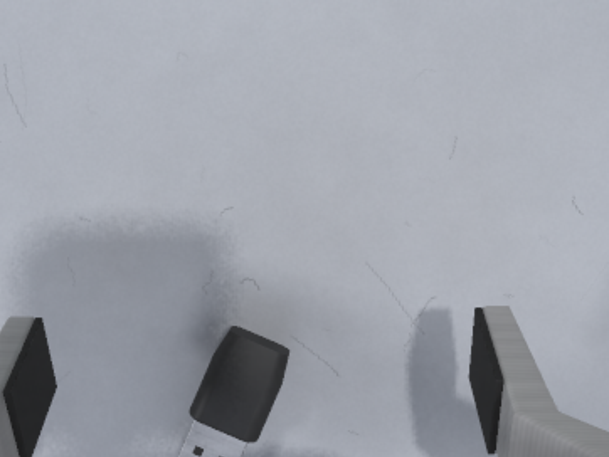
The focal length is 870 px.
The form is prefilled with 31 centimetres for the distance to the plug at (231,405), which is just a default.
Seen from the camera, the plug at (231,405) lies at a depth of 18 centimetres.
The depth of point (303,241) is 18 centimetres.
